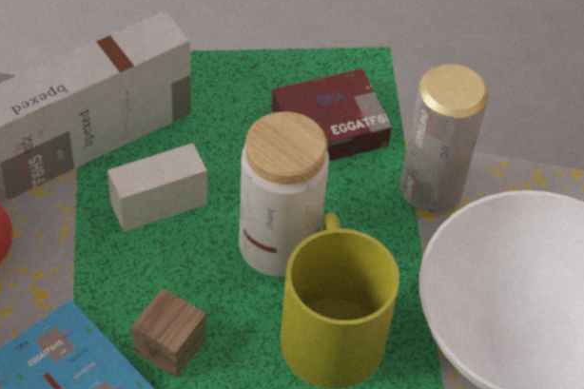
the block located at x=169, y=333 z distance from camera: 95.3 centimeters
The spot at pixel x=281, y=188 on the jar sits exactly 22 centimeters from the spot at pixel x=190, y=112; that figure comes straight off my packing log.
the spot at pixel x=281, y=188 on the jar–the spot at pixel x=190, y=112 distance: 22 centimeters
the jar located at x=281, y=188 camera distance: 94.7 centimeters
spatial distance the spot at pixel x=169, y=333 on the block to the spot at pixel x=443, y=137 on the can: 26 centimeters
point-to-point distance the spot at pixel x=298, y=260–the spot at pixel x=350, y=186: 16.4 centimeters
